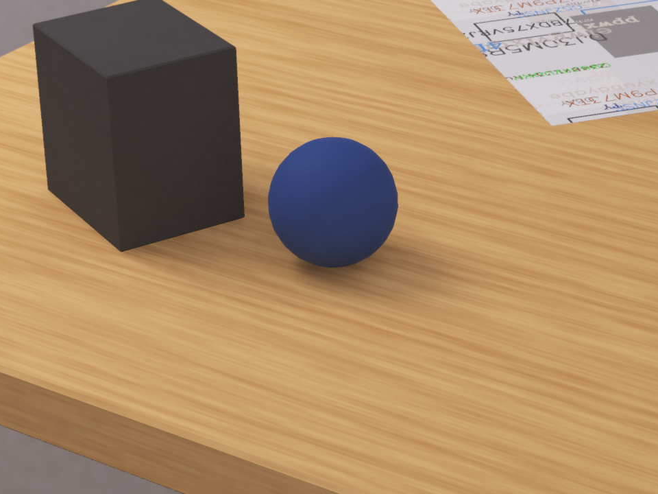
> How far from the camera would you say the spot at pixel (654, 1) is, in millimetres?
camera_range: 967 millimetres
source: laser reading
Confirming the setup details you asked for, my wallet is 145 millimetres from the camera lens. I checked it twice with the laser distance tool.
967 millimetres
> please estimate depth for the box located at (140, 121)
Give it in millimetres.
754 millimetres
